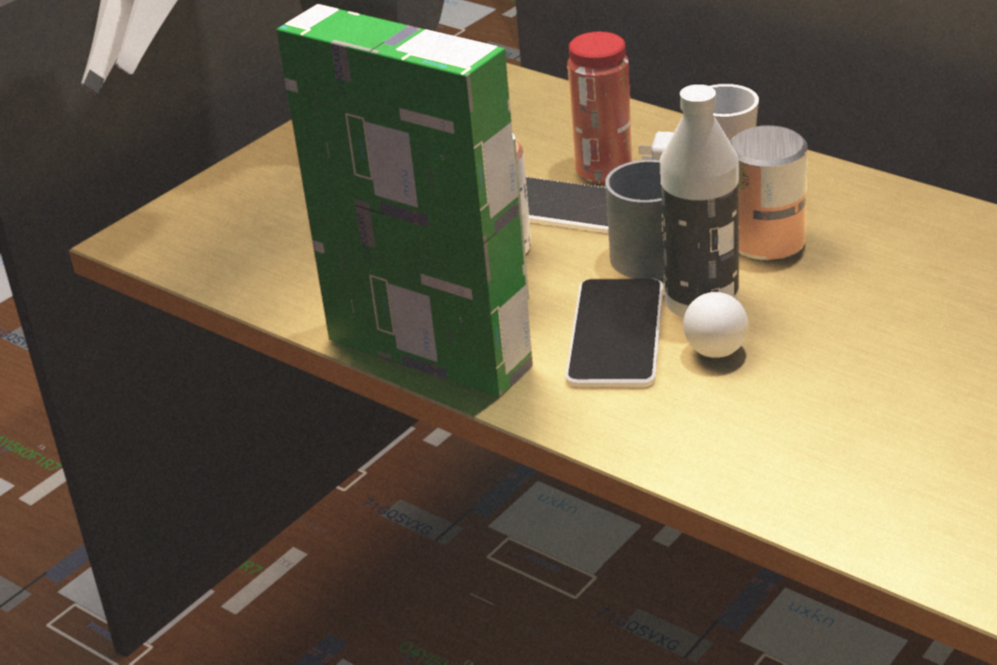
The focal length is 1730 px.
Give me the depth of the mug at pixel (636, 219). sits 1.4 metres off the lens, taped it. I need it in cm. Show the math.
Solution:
Distance ≈ 140.0 cm (given)
Answer: 140.0 cm
